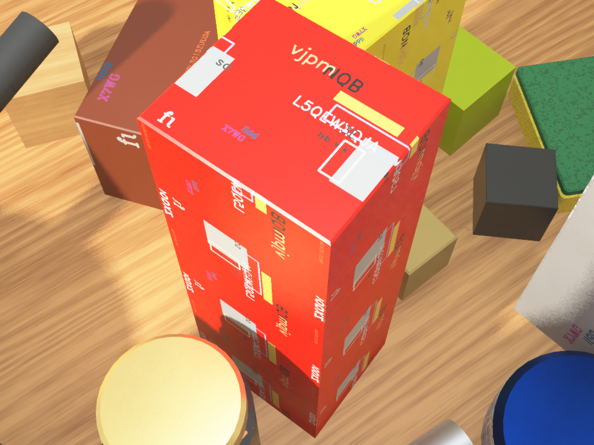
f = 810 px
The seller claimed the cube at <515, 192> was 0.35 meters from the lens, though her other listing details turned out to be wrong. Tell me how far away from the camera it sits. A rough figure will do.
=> 0.43 meters
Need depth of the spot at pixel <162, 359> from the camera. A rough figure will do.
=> 0.31 meters
